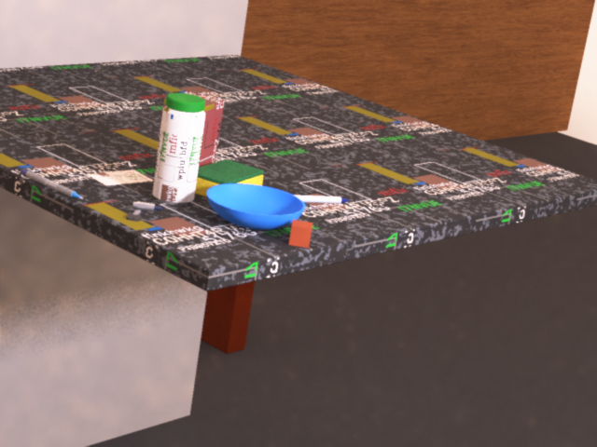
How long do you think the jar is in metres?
0.16
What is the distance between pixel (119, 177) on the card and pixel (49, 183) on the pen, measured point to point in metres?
0.13
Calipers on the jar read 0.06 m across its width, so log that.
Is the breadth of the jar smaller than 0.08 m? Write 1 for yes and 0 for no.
1
